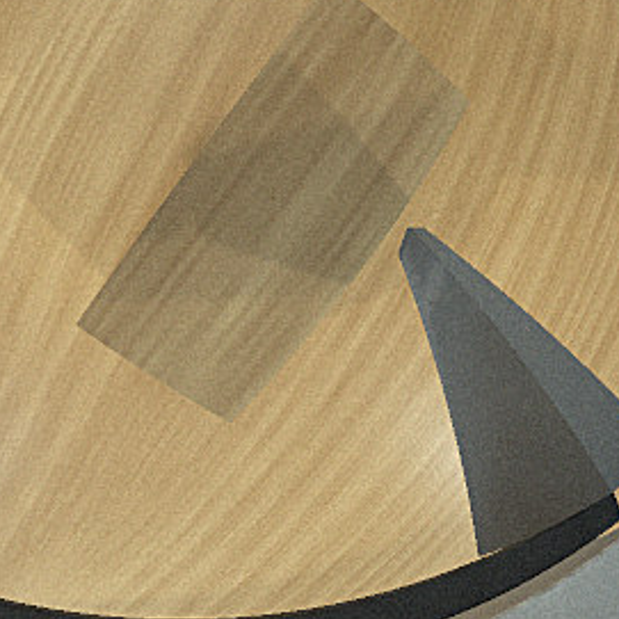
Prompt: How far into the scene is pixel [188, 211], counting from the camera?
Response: about 7.9 cm

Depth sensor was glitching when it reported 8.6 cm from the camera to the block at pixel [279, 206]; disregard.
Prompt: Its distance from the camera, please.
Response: about 8.3 cm

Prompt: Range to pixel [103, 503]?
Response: about 14.3 cm

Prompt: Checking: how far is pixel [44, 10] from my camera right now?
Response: about 7.9 cm

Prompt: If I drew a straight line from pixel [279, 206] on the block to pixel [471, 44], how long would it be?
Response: about 9.8 cm

